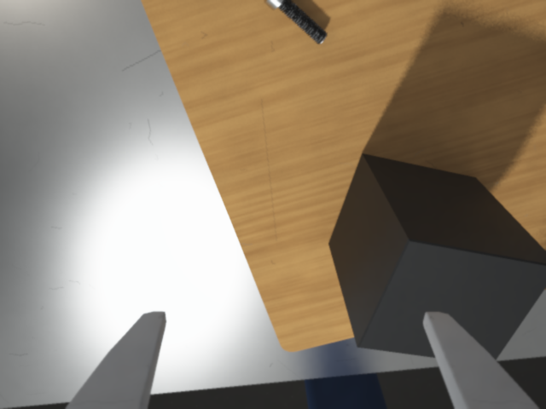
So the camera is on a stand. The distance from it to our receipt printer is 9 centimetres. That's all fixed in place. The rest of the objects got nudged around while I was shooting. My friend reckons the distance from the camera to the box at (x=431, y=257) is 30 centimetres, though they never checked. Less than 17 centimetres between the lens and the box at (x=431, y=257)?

no

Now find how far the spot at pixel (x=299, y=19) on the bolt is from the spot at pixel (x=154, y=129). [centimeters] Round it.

10

